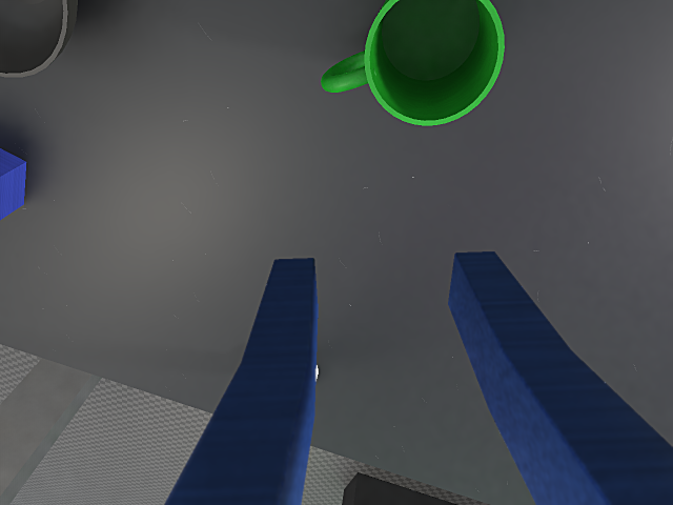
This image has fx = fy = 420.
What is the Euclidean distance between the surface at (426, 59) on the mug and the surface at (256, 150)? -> About 164 mm.
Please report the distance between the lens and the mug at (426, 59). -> About 310 mm.
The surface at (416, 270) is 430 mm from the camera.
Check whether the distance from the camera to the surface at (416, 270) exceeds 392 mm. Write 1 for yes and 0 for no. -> 1
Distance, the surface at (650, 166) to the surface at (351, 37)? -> About 254 mm.
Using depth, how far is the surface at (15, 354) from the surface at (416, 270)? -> About 2437 mm.
